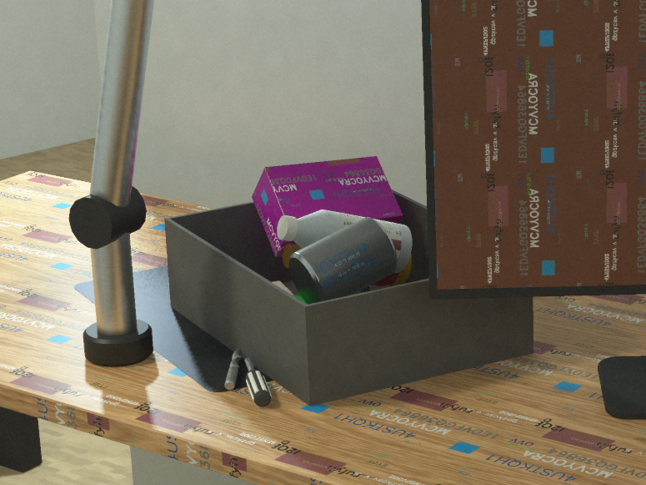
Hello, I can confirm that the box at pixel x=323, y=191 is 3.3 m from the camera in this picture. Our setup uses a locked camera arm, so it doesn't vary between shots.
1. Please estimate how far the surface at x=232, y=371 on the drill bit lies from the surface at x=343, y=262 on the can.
0.23 m
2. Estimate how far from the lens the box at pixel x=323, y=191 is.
3.3 m
